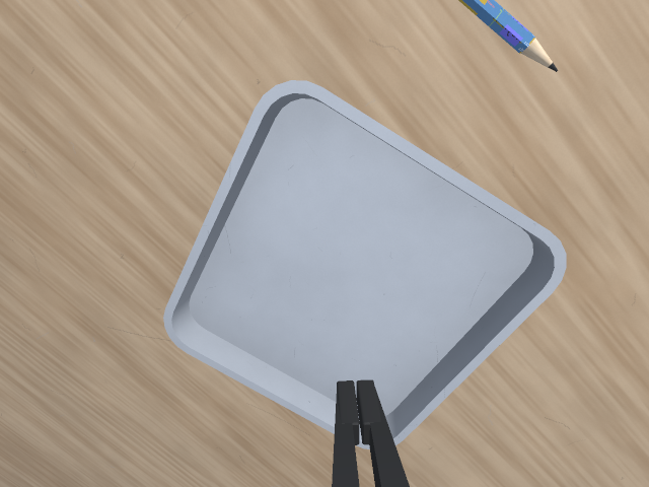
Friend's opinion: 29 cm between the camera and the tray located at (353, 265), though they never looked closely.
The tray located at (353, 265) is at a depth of 20 cm.
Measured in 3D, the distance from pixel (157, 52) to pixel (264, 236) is 12 cm.
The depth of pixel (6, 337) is 27 cm.
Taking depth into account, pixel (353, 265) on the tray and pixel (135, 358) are 20 cm apart.
